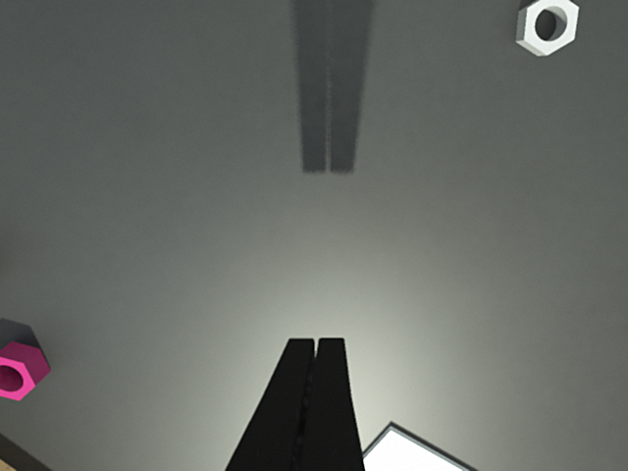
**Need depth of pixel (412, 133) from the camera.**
13 centimeters

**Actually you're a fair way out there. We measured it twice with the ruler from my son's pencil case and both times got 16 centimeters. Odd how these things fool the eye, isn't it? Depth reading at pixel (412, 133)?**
16 centimeters

